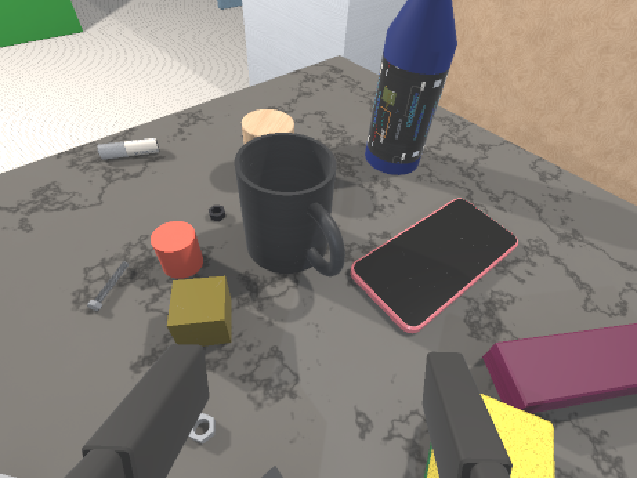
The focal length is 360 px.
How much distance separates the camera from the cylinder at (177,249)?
0.26 m

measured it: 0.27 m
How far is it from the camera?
0.27 m

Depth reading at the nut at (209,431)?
0.22 m

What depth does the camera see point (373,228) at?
0.34 m

